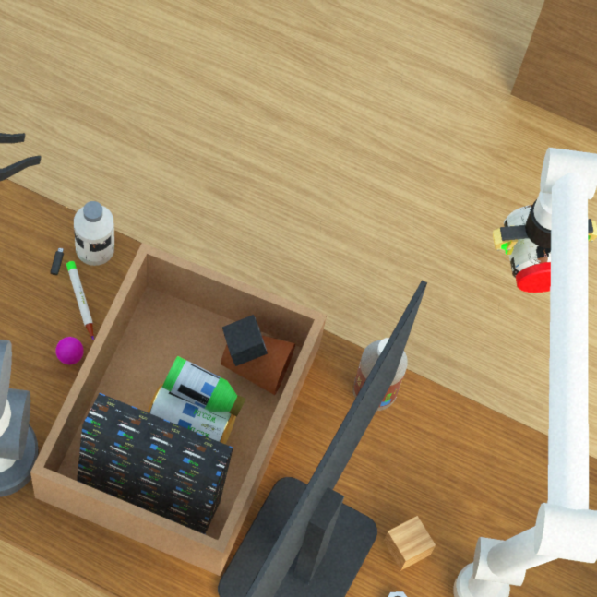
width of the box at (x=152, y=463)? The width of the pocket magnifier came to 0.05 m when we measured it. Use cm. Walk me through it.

Distance: about 253.6 cm
Edge pixels: (81, 434), (221, 492)
Size in pixels = sqrt((221 - 81)^2 + (492 - 434)^2) = 152 px
Focal length: about 1780 px
Real size = distance * size in pixels / focal length = 253.6 * 152 / 1780 = 21.7 cm
